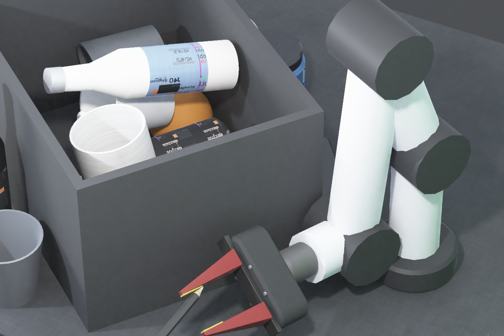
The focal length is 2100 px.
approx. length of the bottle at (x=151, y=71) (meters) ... 0.24
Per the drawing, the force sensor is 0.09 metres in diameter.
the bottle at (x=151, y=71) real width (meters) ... 0.06
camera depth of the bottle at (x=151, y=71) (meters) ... 2.46
